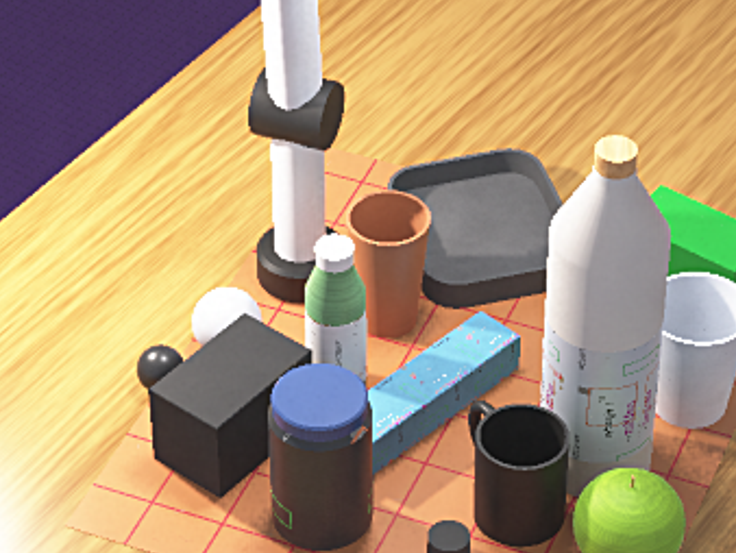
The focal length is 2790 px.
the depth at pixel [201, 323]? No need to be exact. around 2.2 metres
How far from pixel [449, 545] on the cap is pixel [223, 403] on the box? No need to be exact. around 0.2 metres
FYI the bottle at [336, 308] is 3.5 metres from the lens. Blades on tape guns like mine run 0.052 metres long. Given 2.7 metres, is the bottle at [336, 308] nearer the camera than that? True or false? false
